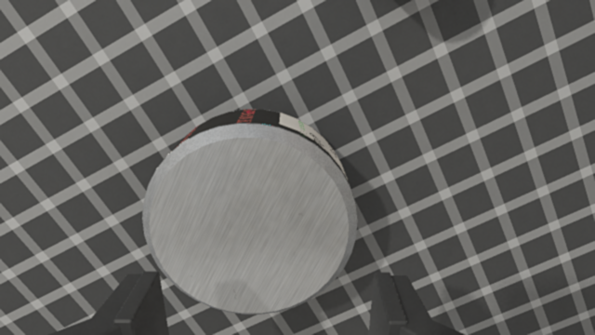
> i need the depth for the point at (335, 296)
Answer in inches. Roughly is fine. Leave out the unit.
8
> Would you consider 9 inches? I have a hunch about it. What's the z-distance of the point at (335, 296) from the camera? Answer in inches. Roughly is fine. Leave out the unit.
8
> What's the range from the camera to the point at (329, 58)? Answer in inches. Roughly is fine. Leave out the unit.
6
